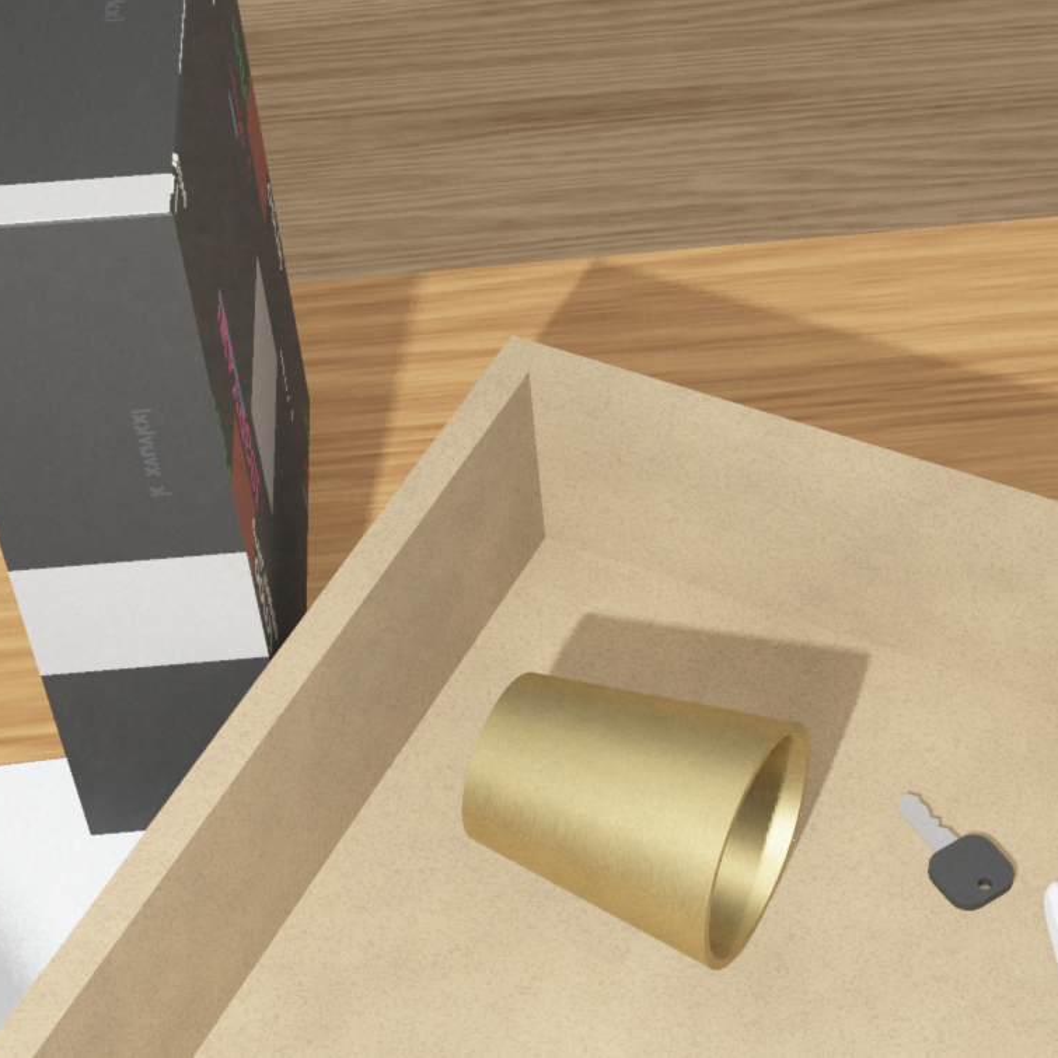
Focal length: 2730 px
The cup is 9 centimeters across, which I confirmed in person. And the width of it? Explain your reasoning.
Real size = 9.0 cm, as given
No estimate is needed, so the answer is 9.0 cm.
